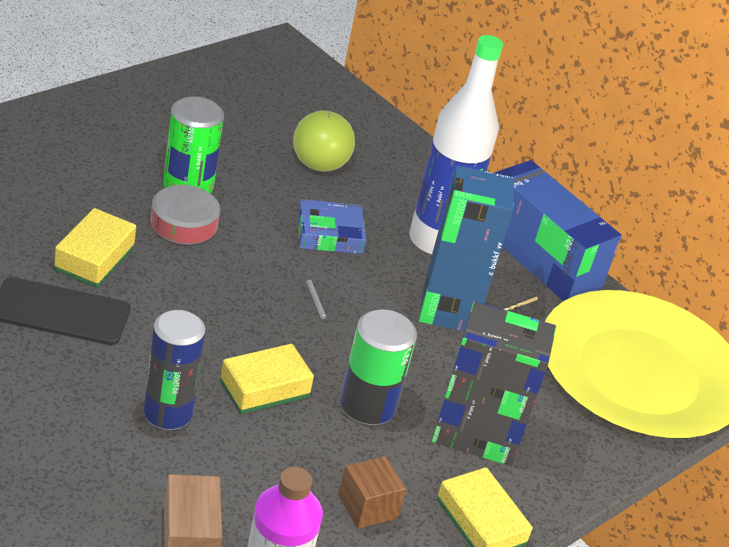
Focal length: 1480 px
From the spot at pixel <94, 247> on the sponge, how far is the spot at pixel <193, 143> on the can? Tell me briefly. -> 0.2 m or so.
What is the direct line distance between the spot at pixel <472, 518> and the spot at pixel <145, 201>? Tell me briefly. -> Close to 0.63 m.
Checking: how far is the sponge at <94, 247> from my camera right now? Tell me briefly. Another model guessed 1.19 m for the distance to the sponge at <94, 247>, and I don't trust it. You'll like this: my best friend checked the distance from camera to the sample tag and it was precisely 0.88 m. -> Around 1.75 m.
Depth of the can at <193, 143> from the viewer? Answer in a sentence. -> The depth is 1.85 m.
